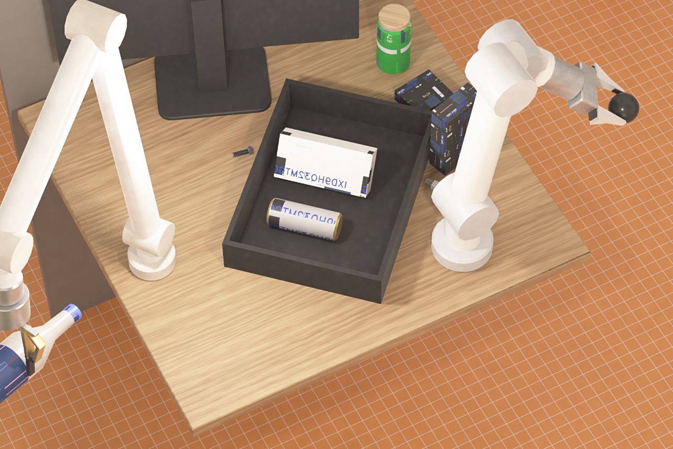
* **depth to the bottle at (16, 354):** 3.47 meters.
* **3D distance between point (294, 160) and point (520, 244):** 0.45 meters.
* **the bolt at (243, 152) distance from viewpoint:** 4.08 meters.
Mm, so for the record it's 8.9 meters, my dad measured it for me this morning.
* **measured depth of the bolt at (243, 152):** 8.9 meters.
